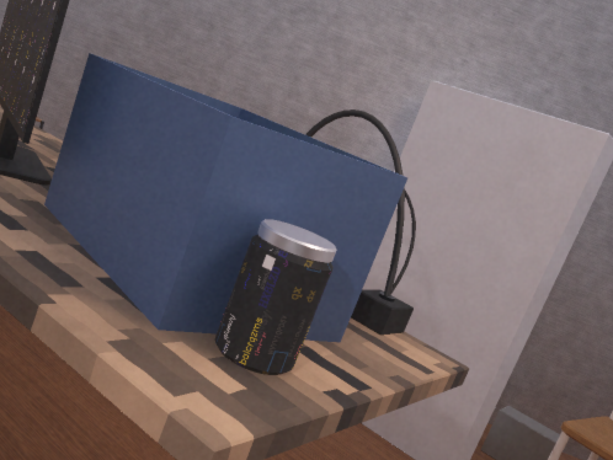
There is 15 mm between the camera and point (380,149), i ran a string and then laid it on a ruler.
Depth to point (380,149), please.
About 3057 mm, going by the photo. Is 15 mm a typo?
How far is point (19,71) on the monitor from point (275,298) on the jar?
about 610 mm
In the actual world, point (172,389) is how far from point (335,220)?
about 282 mm
